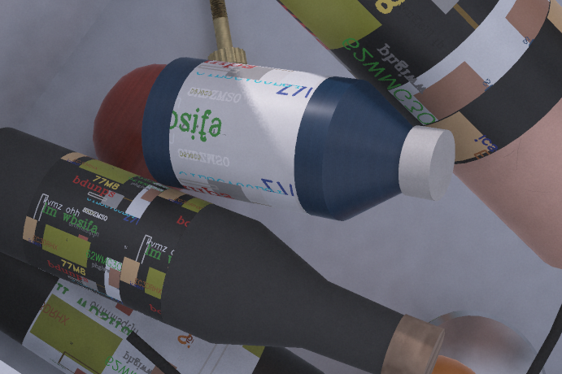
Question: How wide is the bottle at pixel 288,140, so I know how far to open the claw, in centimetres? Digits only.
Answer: 6.1

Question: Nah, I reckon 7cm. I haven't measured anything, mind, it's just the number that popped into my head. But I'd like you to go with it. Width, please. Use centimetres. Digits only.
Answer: 6.1

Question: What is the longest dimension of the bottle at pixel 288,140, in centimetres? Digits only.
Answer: 13.7

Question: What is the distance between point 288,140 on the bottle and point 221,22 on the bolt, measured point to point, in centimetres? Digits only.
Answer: 25.6

